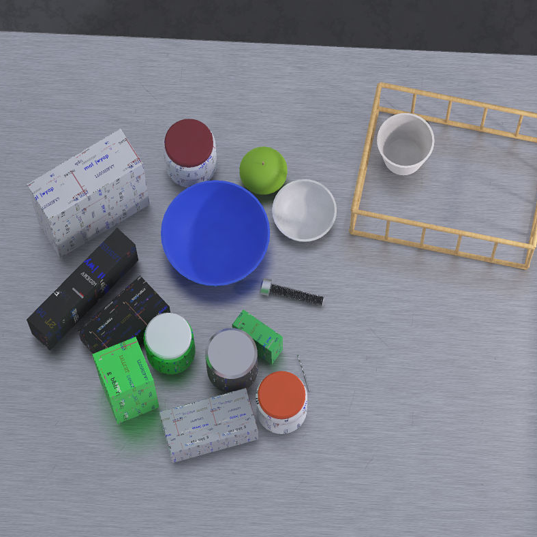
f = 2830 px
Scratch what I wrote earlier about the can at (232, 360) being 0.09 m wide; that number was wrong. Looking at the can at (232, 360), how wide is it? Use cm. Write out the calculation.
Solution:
Distance from the camera ~ 399.6 cm
Endpoints: (206, 363), (257, 356)
Span in the image = sqrt((257 - 206)**2 + (363 - 356)**2) = 51 px
Actual span = distance from the camera * span in the image / focal length = 399.6 * 51 / 2830 = 7.2 cm
